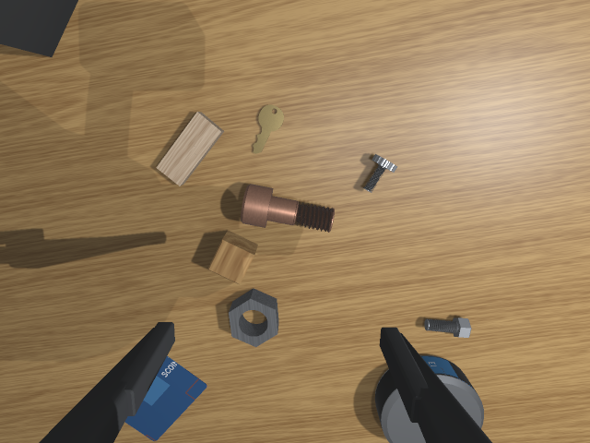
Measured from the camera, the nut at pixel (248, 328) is 12.7 inches away.
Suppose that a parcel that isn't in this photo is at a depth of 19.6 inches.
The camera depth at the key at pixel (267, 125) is 11.3 inches.
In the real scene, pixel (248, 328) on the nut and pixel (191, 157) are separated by 5.9 inches, point to point.
